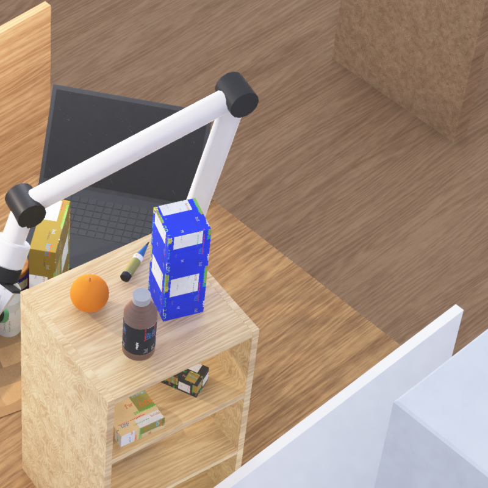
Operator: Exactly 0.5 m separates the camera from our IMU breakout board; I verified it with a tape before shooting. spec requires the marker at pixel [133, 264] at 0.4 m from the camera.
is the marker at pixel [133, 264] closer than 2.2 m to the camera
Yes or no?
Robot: No
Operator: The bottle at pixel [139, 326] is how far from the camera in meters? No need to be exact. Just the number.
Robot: 3.1
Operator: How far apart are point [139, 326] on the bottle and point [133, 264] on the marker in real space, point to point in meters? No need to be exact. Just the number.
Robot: 0.2
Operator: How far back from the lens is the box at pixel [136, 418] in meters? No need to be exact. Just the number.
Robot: 3.2
